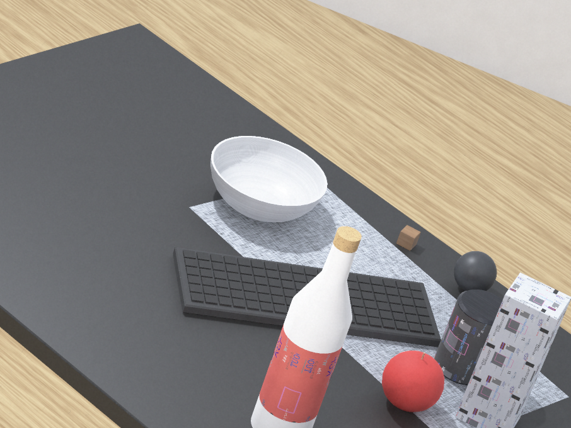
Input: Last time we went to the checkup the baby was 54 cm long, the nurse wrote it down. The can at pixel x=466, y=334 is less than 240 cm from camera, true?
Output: no
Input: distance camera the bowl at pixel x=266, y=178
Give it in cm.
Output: 327
